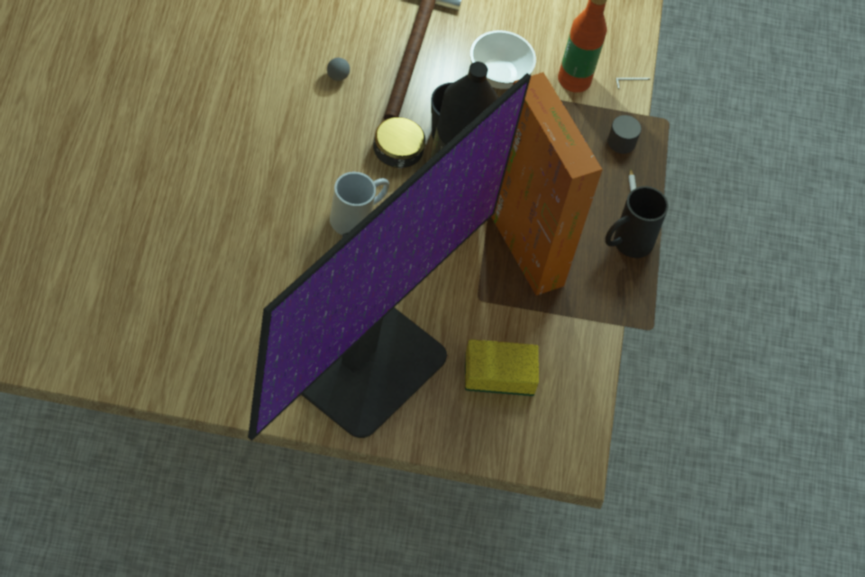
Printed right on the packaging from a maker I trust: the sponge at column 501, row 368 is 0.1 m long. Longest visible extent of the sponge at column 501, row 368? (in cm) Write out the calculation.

Real size ≈ 10.0 cm (from the question)
No estimate is needed, so the answer is 10.0 cm.
